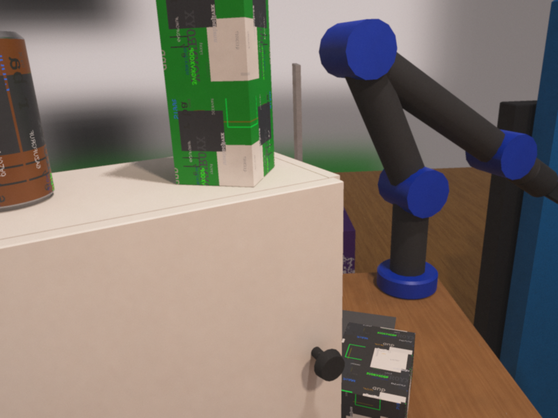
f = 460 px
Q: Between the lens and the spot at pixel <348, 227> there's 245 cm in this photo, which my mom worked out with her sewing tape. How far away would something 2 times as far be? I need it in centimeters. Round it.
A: 490 cm
